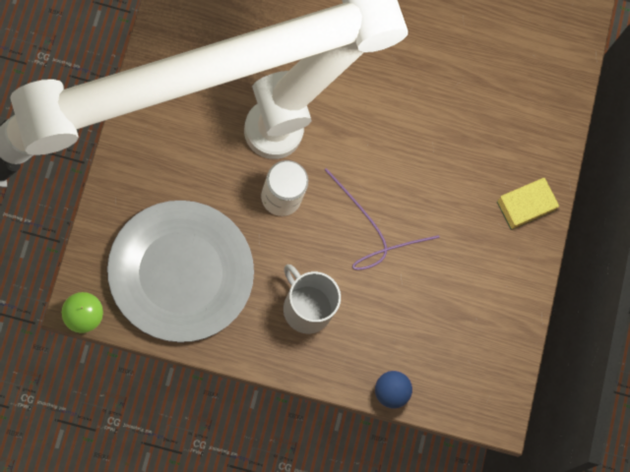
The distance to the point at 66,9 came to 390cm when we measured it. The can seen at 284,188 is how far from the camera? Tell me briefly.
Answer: 292cm.
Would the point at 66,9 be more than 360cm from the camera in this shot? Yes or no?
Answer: yes
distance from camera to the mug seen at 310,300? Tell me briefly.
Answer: 299cm from the camera.
